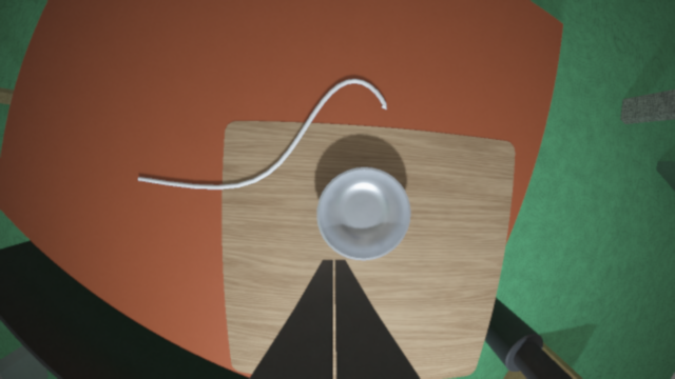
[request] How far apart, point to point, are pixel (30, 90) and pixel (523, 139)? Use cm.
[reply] 102.8
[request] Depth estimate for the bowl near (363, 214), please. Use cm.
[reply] 41.8
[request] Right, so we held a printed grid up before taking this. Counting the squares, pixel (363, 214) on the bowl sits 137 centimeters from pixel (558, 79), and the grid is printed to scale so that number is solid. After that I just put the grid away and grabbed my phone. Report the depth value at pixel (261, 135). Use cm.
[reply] 41.8
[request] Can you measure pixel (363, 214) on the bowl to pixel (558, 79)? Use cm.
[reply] 137
